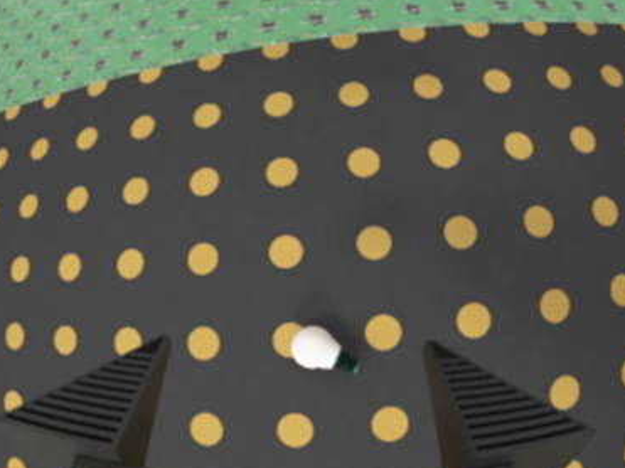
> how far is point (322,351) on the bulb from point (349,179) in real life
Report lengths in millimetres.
118
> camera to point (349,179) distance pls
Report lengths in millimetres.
288
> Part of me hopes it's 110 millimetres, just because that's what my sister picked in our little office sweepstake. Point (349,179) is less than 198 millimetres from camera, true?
Nope
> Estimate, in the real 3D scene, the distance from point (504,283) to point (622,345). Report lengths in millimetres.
102
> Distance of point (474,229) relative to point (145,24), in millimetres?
1762
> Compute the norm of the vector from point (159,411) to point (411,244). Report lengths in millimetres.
201
